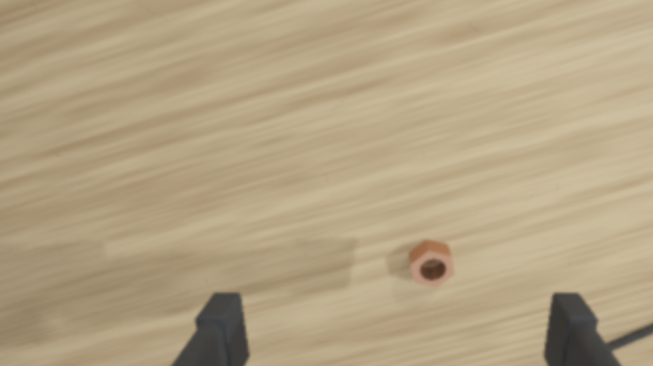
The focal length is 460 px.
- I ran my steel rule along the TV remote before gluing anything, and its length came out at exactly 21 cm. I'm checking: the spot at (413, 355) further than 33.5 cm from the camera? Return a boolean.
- False
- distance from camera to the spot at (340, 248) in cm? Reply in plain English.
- The spot at (340, 248) has a depth from the camera of 21.4 cm.
